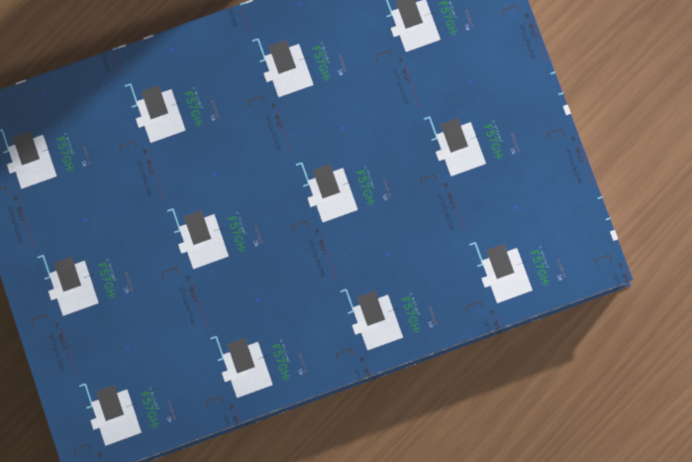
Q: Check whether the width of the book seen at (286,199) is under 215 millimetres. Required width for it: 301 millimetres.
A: yes
